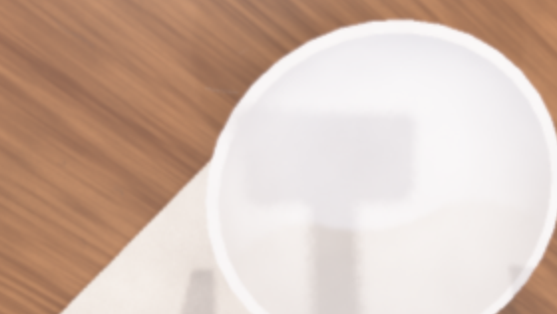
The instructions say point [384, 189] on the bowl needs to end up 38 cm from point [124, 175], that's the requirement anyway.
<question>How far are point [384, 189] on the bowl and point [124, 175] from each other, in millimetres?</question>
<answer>About 80 mm.</answer>
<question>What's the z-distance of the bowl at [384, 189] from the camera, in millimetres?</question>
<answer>About 181 mm.</answer>
